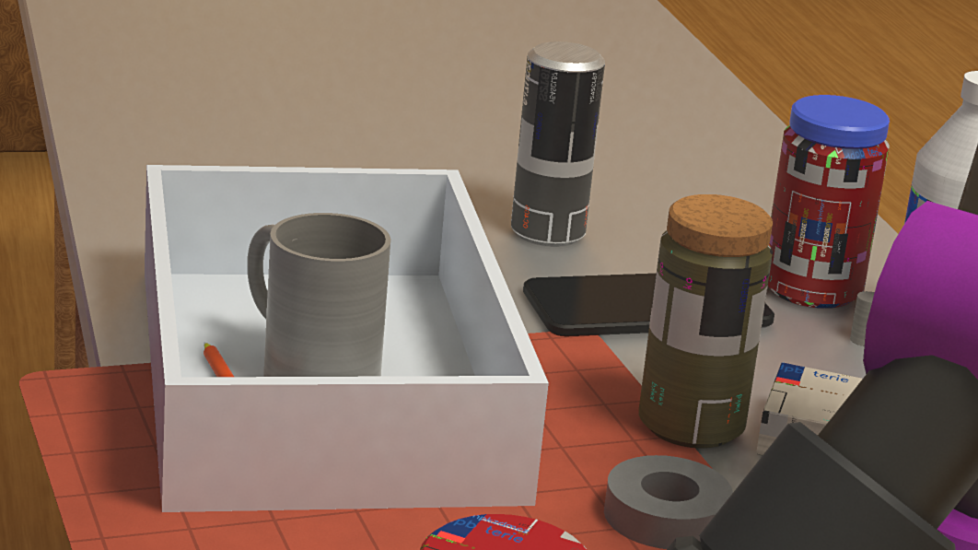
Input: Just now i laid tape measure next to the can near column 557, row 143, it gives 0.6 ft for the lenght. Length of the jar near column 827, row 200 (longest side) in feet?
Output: 0.6 ft
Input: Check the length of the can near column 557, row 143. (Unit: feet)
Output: 0.6 ft
